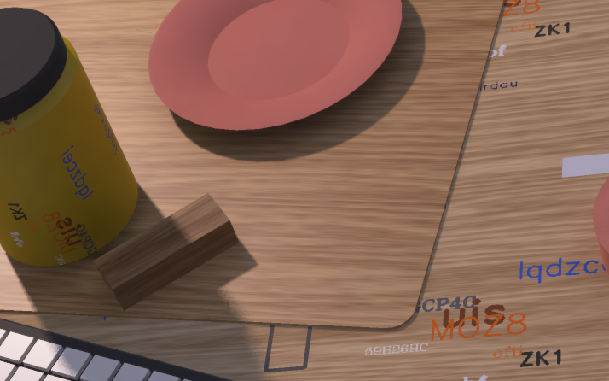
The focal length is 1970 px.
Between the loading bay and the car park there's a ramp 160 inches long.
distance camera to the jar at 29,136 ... 40.7 inches
